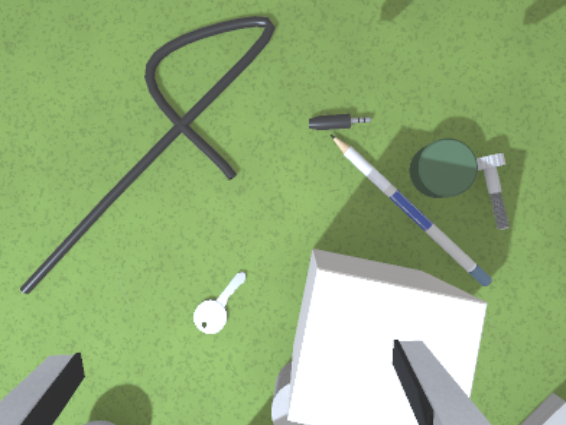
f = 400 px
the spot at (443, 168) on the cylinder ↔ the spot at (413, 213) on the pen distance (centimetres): 3.5
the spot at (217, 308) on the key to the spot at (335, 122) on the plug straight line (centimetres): 14.7
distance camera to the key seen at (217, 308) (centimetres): 27
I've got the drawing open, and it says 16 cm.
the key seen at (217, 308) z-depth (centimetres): 16
